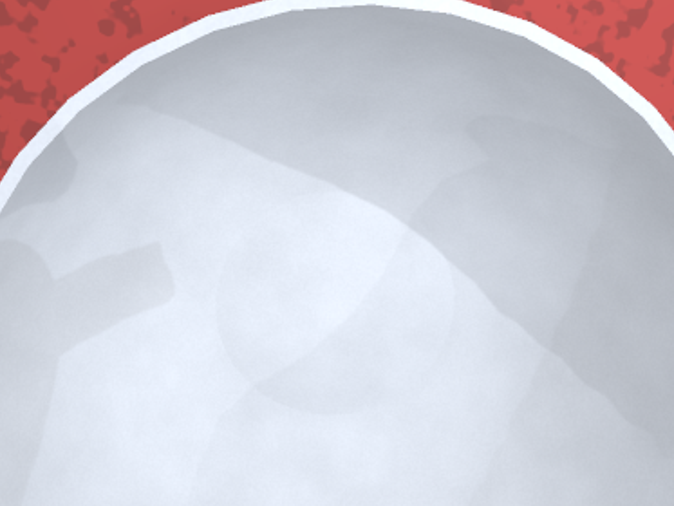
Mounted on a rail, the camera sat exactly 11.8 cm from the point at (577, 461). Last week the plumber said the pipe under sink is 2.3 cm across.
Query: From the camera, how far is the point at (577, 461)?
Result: 11.8 cm
